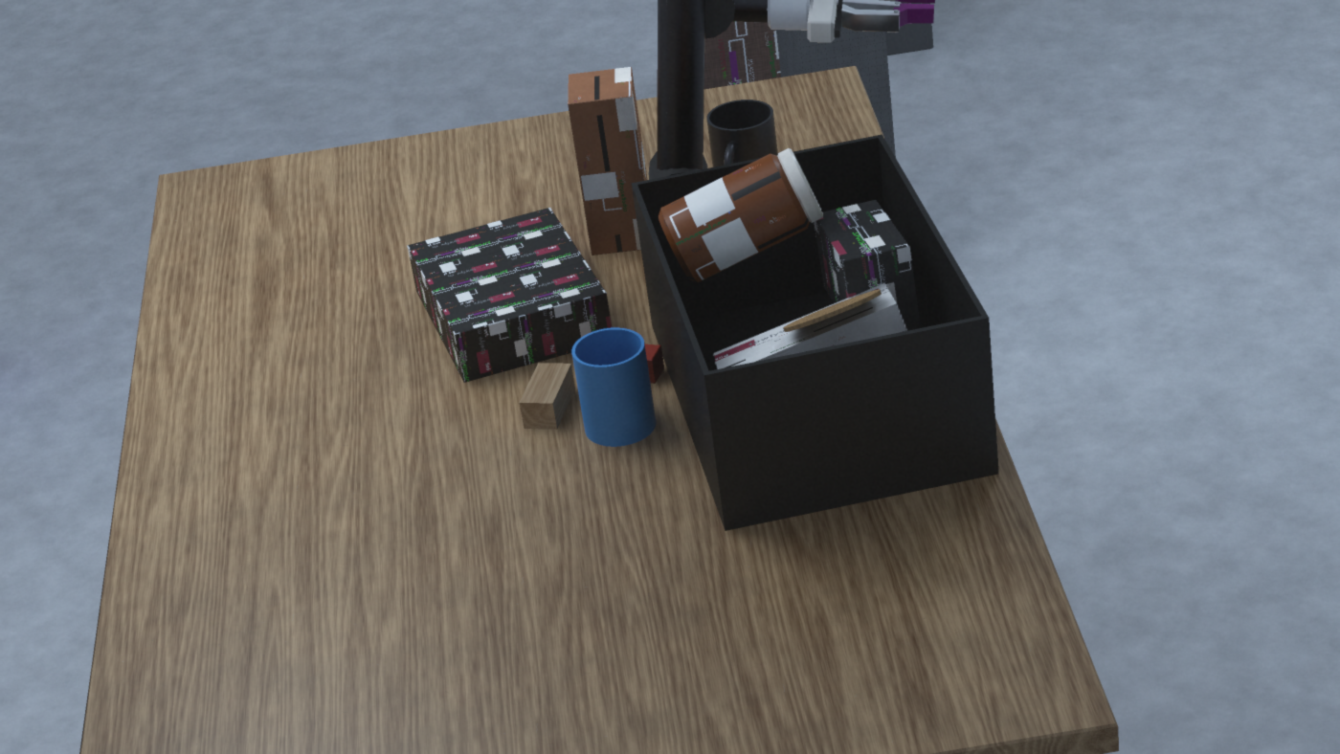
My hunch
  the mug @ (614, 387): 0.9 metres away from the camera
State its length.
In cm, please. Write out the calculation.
Distance from the camera ≈ 249.4 cm
Edge pixels: (605, 328), (622, 445)
Span in the image = sqrt((622 - 605)^2 + (445 - 328)^2) = 118 px
Focal length ≈ 2570 px
Physical span = distance from the camera * span in the image / focal length = 249.4 * 118 / 2570 = 11.5 cm
